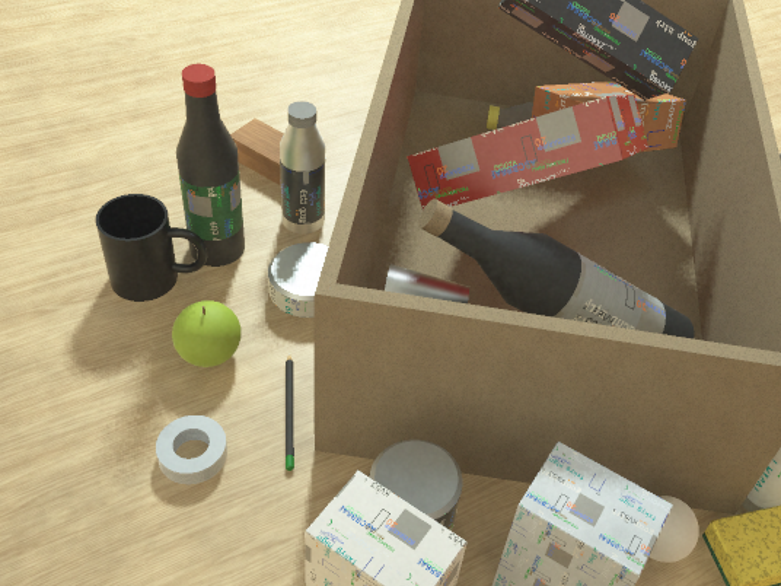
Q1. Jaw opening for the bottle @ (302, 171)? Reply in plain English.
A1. The width of the bottle @ (302, 171) is 47 millimetres.

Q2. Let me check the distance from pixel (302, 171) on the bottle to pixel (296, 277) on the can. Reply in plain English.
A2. Straight-line distance, pixel (302, 171) on the bottle to pixel (296, 277) on the can: 117 millimetres.

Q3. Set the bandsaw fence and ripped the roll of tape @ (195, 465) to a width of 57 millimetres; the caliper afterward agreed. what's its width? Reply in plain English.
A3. Edge to edge, the roll of tape @ (195, 465) spans 57 millimetres.

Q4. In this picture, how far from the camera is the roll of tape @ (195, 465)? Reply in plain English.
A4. The roll of tape @ (195, 465) sits 744 millimetres from the camera.

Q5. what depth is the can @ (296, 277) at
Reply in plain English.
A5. The distance from the camera to the can @ (296, 277) is 881 millimetres.

